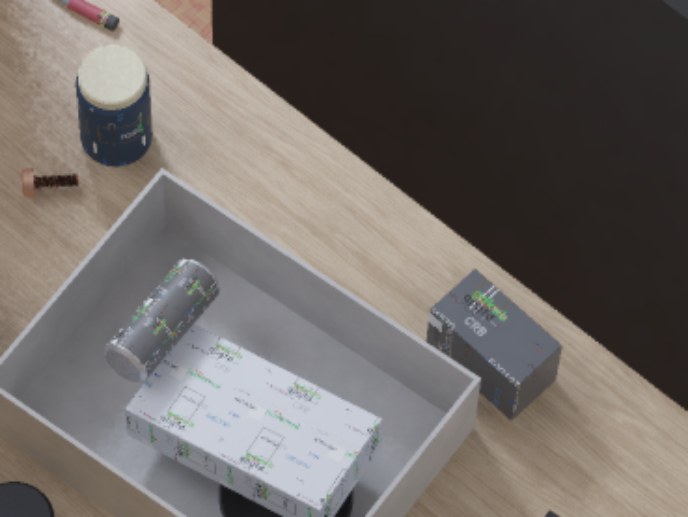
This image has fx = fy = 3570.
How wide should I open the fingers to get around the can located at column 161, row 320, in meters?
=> approx. 0.05 metres
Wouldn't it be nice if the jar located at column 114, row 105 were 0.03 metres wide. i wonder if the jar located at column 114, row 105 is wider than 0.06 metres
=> yep
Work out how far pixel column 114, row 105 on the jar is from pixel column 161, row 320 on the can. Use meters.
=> approx. 0.25 metres
